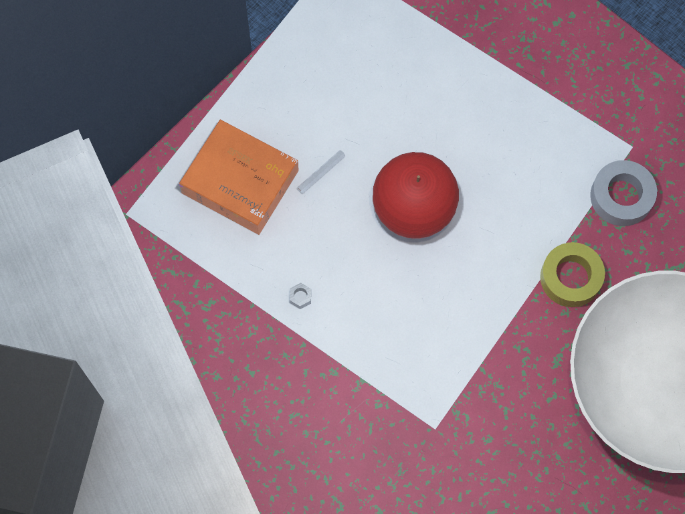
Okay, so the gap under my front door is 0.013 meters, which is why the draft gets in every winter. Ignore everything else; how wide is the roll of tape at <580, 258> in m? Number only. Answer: 0.05
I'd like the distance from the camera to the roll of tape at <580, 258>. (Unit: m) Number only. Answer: 1.3
